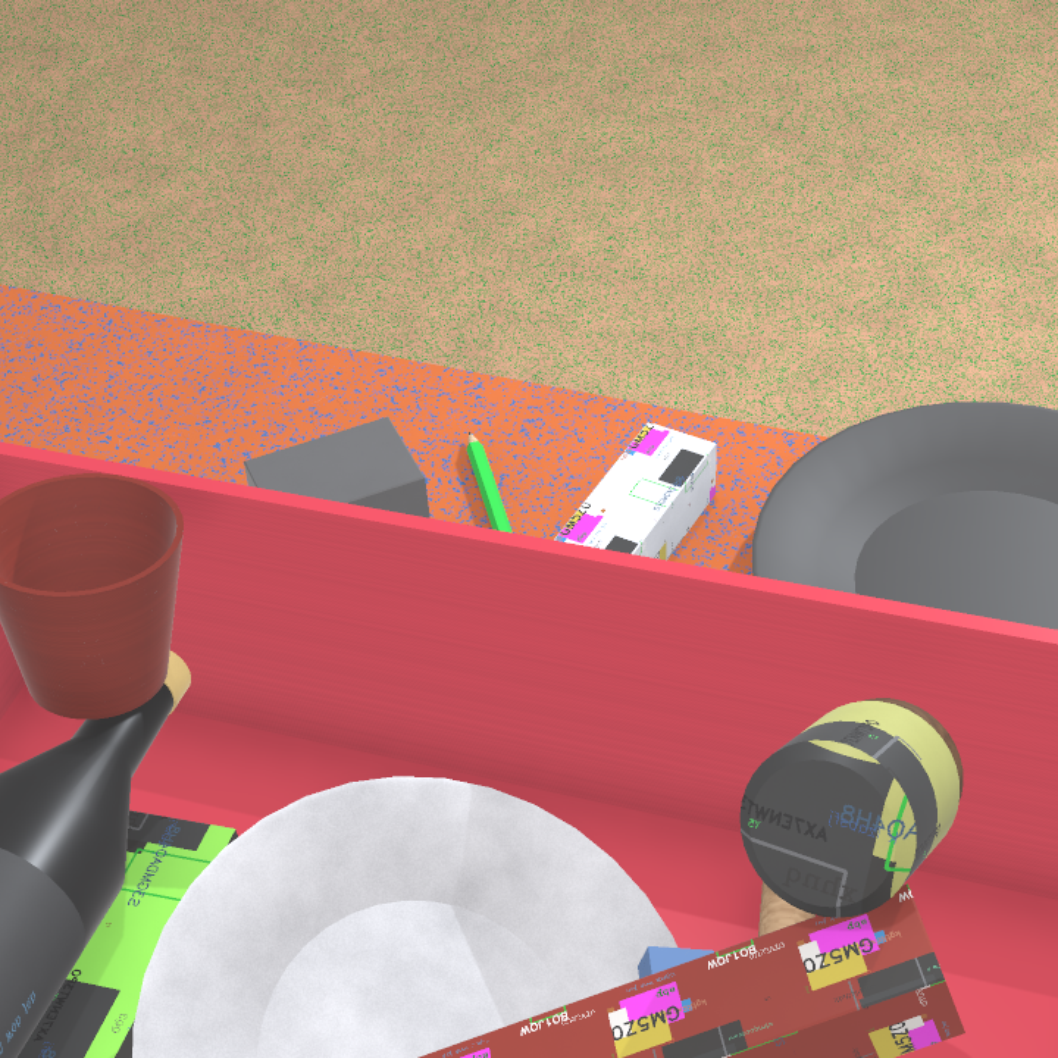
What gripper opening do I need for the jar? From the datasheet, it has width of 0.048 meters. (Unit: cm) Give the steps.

Real span ~ 4.8 cm (given)
There's nothing to calculate: the width is 4.8 cm.
